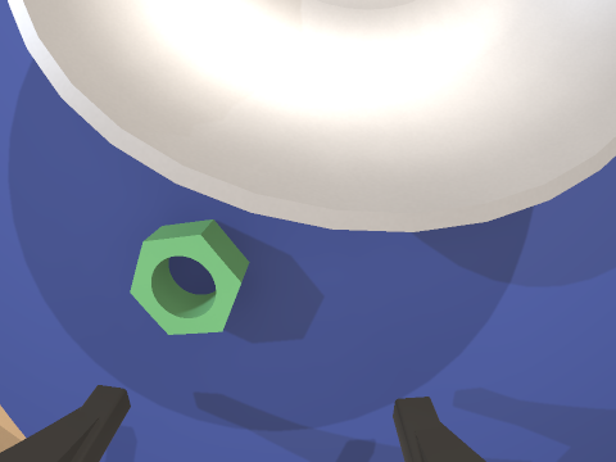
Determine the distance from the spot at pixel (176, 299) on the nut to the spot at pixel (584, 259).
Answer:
12.3cm
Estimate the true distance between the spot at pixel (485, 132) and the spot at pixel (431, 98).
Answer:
1.5cm
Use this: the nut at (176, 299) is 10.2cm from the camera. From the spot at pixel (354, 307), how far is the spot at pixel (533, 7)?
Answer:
9.3cm
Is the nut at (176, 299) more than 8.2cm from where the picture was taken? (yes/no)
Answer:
Yes
